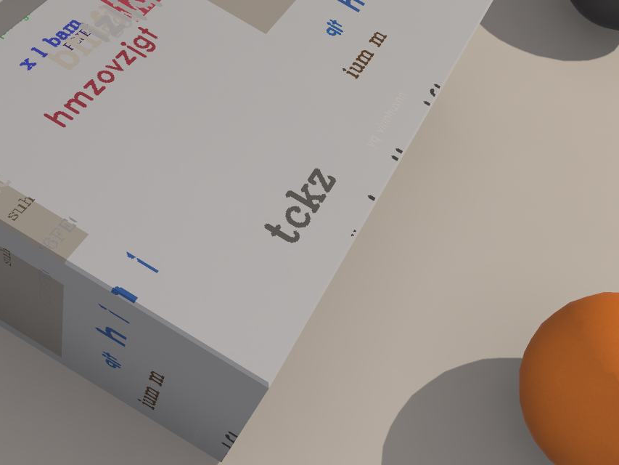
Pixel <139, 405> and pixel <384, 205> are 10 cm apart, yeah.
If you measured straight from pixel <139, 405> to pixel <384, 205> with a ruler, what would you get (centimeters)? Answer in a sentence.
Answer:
No need to estimate: it's 10 cm.
